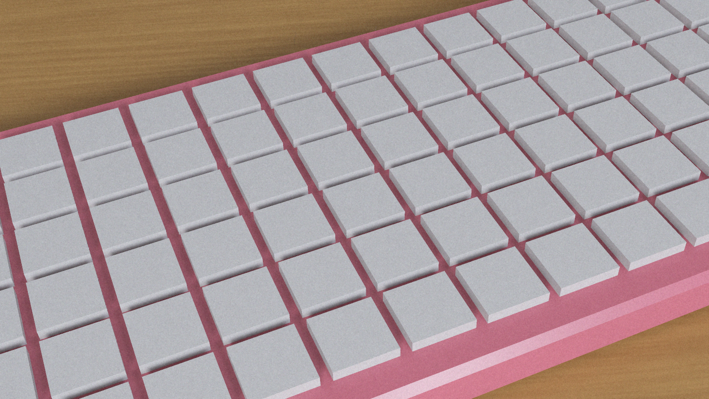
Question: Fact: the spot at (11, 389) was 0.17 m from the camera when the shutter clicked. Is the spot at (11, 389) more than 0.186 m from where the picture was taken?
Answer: No.

